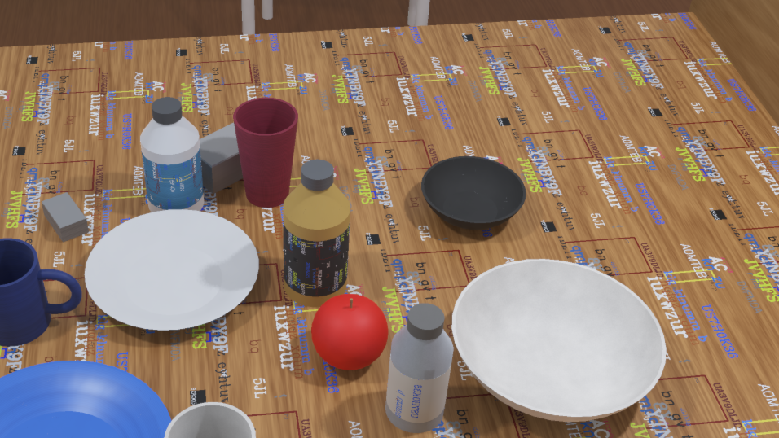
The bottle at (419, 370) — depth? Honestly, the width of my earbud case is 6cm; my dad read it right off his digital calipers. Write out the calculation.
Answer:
True size ≈ 5.0 cm
Edge pixels: (390, 364), (450, 371)
Apparent size = √((450 - 390)² + (371 - 364)²) = 60 px
Focal length ≈ 1040 px
Depth = focal length · true size / apparent size = 1040 · 5.0 / 60 = 86.7 cm
